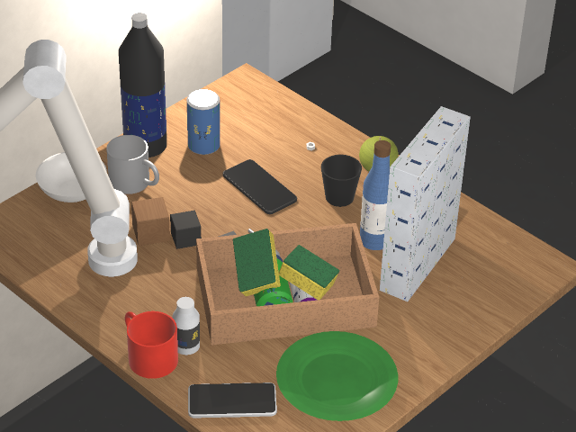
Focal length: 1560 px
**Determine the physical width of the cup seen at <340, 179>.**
~0.07 metres.

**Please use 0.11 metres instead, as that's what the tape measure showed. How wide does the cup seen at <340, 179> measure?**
0.11 metres.

